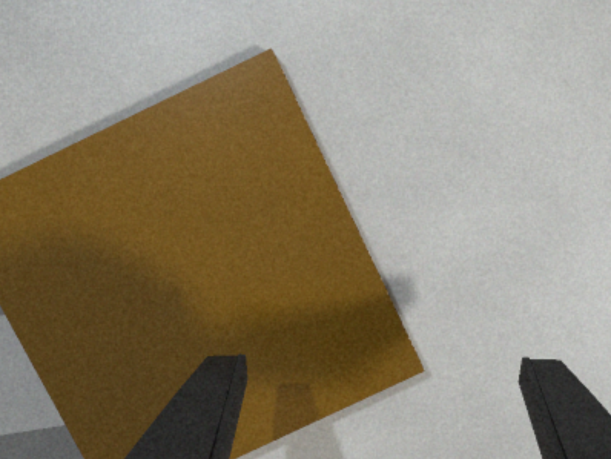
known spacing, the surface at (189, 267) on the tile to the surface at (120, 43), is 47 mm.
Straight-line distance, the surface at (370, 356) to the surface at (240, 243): 35 mm.
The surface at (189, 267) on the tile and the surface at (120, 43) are 47 mm apart.
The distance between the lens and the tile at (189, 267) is 134 mm.
